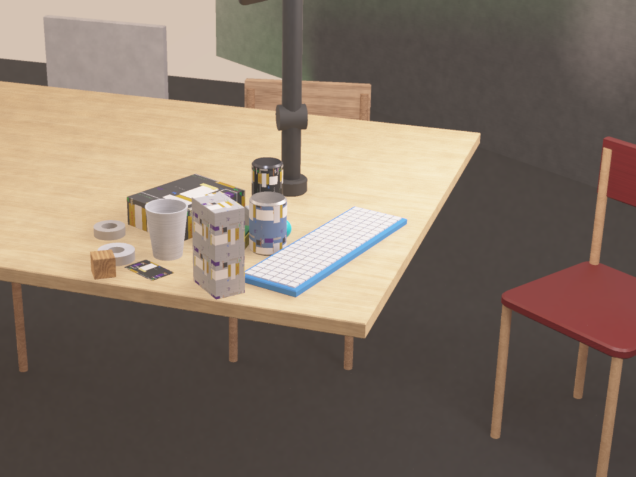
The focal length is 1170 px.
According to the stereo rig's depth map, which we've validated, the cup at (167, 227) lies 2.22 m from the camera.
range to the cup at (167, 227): 2.22 m
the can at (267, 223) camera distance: 2.26 m
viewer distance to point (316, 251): 2.27 m
